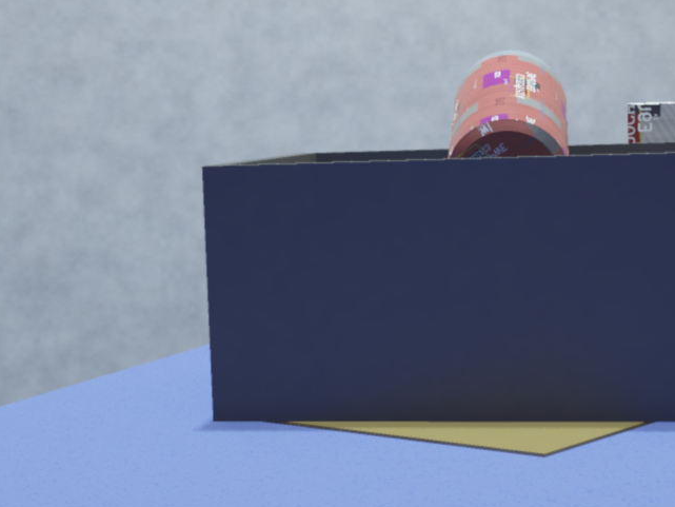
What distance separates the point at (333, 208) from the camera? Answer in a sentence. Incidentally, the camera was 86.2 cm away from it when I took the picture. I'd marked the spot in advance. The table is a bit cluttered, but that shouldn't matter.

It's 86.2 cm away.

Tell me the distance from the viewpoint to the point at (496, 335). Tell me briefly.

85 cm from the camera.

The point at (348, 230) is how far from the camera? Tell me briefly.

86.1 cm.

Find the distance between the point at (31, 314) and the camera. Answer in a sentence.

The camera is 303.2 cm from the point at (31, 314).

